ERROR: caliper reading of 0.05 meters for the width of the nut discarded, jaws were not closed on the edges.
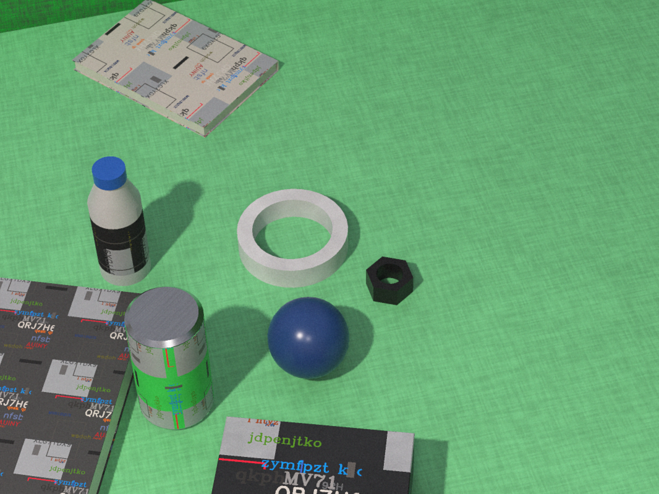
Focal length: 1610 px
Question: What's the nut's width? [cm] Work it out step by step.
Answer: Depth ≈ 147.9 cm
Opposite edges: (366, 277), (412, 284)
Span in the image = sqrt((412 - 366)^2 + (284 - 277)^2) = 47 px
Real span = depth * span in the image / focal length = 147.9 * 47 / 1610 = 4.3 cm
